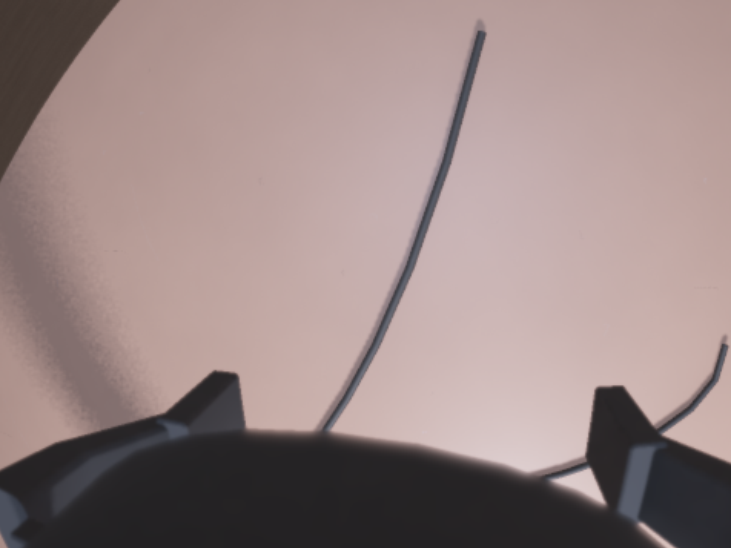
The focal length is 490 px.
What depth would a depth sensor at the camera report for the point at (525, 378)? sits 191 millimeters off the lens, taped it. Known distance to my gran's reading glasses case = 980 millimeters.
191 millimeters
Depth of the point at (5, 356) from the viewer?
~248 millimeters
